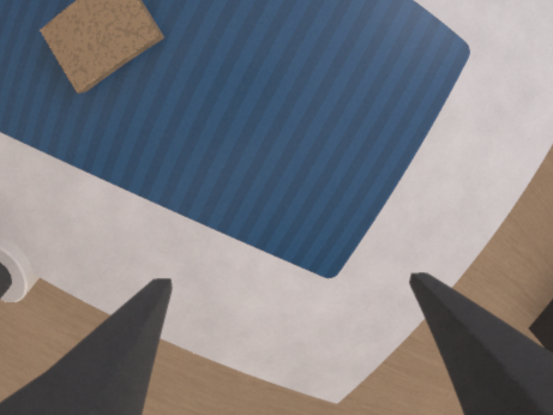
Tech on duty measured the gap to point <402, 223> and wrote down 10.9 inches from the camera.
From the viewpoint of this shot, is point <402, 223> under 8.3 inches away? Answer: No
